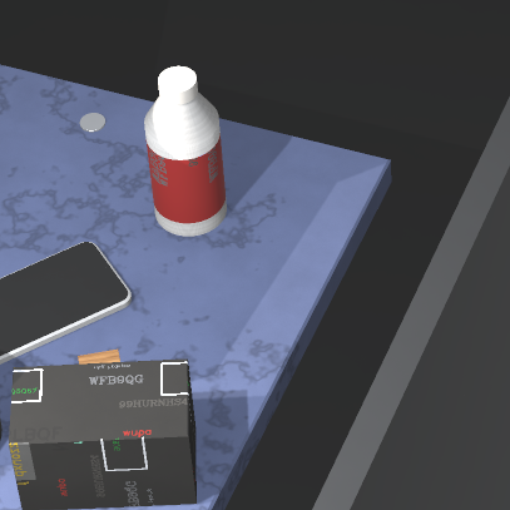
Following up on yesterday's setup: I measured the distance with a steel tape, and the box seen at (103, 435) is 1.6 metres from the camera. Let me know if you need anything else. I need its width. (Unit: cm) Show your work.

Depth = 160.0 cm (as stated)
Edge pixels: (8, 439), (194, 431)
Span in the image = √((194 - 8)² + (439 - 431)²) = 186 px
Focal length ≈ 2260 px
Actual span = depth × span in the image / focal length = 160.0 × 186 / 2260 = 13.2 cm
